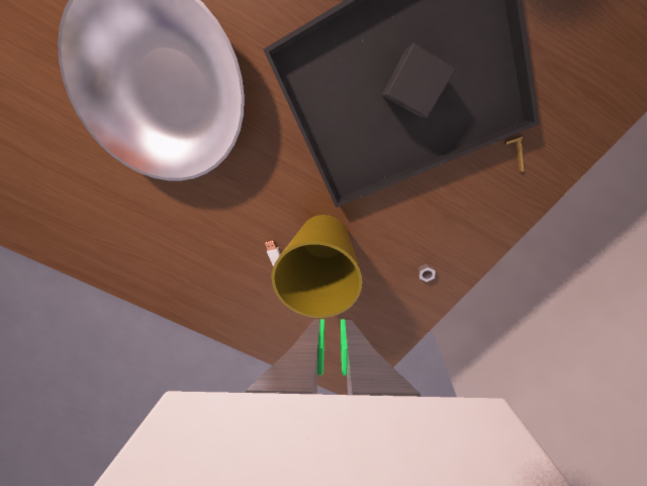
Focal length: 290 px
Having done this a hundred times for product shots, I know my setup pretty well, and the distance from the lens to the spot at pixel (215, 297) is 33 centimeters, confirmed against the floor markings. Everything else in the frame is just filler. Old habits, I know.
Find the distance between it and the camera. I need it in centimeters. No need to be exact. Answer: 33 centimeters
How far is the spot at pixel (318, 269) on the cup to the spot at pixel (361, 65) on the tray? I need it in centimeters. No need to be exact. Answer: roughly 17 centimeters
